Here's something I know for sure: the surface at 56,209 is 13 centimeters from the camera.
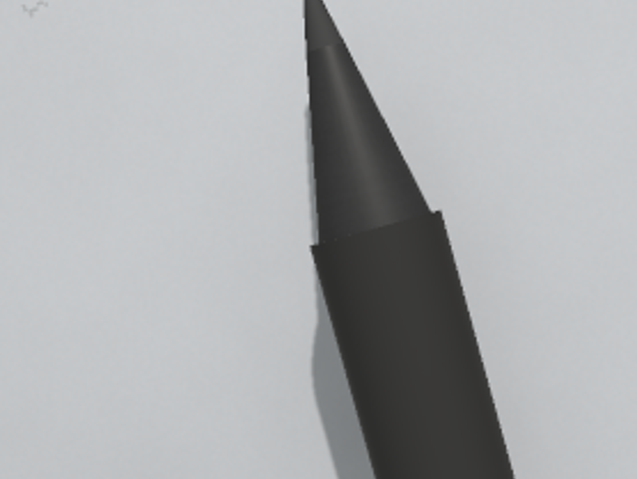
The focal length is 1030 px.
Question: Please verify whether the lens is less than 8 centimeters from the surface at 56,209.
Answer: No.

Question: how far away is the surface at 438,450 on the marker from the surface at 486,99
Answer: 4 centimeters.

